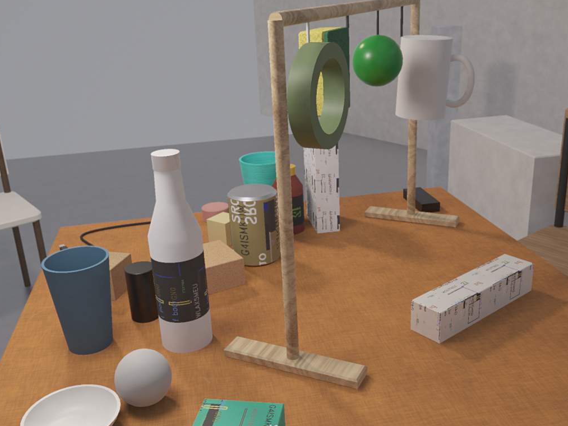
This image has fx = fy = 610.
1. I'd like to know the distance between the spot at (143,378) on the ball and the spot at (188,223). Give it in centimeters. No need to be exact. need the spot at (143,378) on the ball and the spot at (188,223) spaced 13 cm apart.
around 17 cm
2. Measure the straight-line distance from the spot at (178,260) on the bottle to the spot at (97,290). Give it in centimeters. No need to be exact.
around 10 cm
